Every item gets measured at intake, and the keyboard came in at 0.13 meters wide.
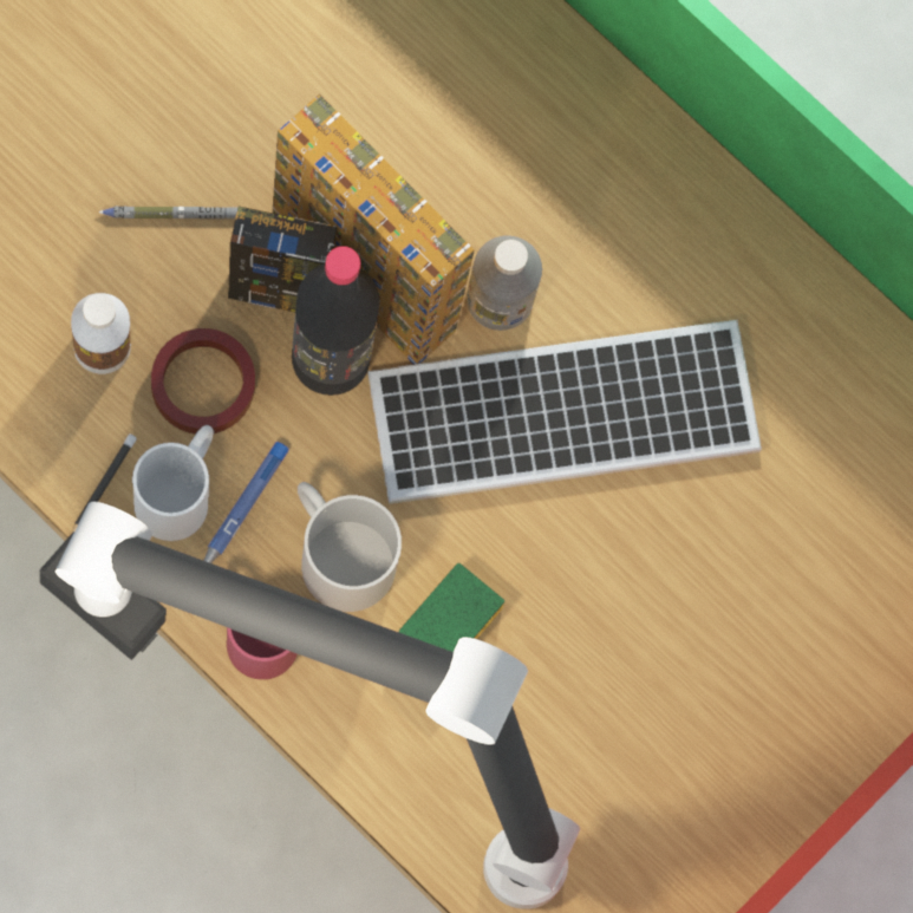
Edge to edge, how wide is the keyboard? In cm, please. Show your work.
True span = 13.0 cm (your figure)
No estimate is needed, so the answer is 13.0 cm.
